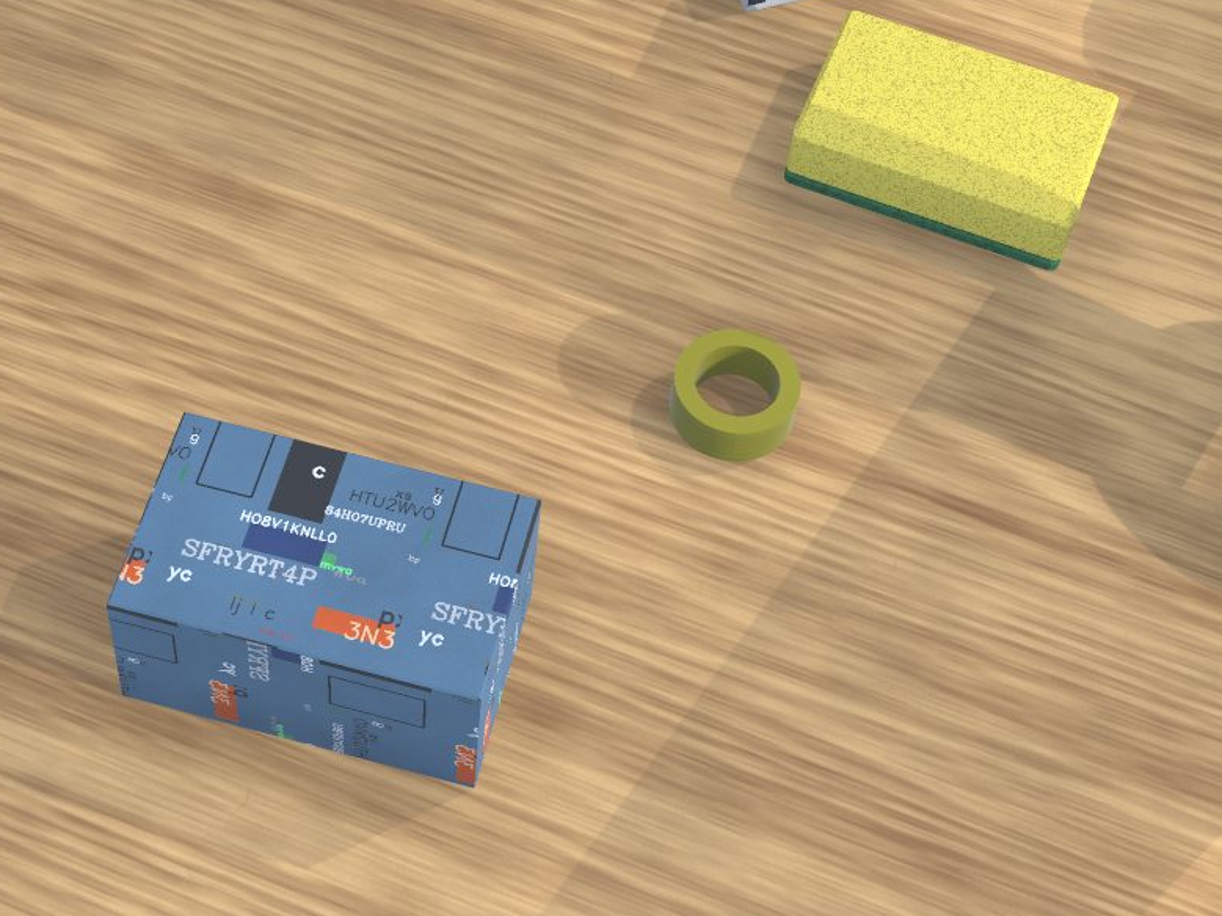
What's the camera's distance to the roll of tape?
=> About 964 mm
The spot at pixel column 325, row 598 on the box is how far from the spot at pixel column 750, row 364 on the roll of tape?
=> About 215 mm
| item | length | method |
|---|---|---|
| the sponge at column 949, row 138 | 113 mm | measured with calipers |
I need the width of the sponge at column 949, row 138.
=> About 78 mm
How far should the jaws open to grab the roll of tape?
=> About 46 mm
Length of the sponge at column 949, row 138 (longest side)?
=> 113 mm
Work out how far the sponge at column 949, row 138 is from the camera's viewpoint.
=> About 997 mm
